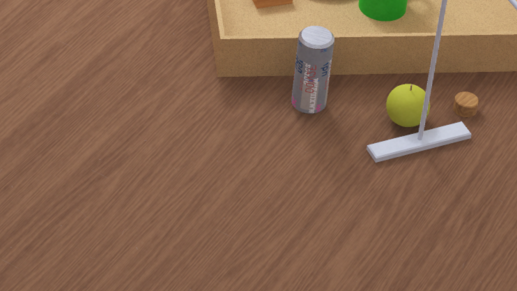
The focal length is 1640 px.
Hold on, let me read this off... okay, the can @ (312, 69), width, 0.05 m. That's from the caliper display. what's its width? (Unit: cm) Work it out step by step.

Actual size ≈ 5.0 cm (as stated)
So the width is 5.0 cm.
